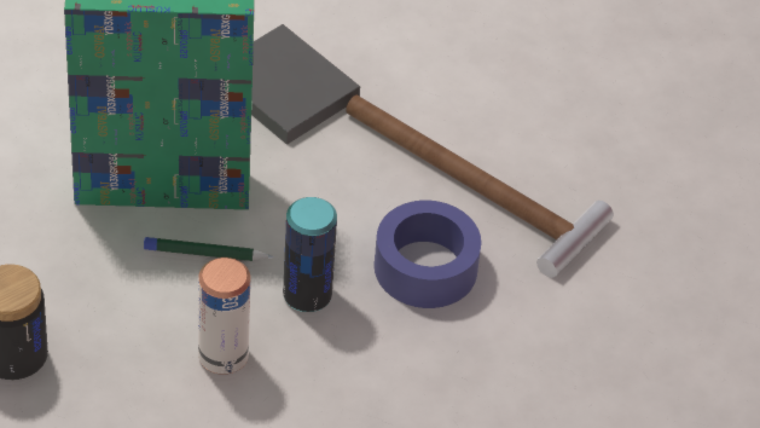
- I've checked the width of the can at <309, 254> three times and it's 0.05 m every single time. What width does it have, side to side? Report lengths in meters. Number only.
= 0.05
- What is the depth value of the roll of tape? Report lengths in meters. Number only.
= 2.56
